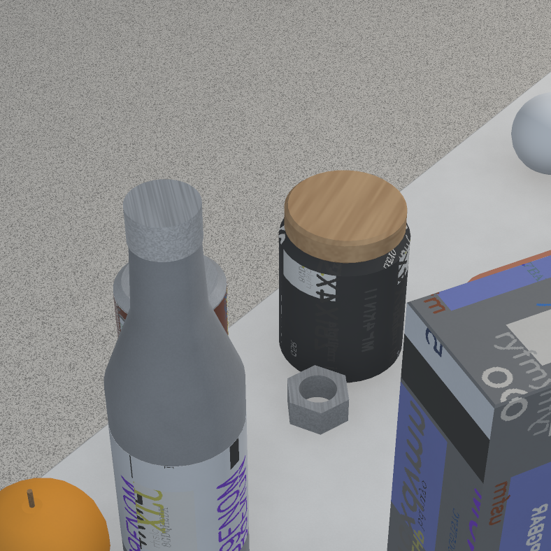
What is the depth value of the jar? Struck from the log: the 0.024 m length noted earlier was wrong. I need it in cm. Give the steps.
Actual size ≈ 11.3 cm
Opposite edges: (344, 170), (344, 374)
Size in pixels = 374 − 170 = 204 px
Focal length ≈ 1370 px
Distance = focal length × actual size ÷ size in pixels = 1370 × 11.3 ÷ 204 = 75.9 cm
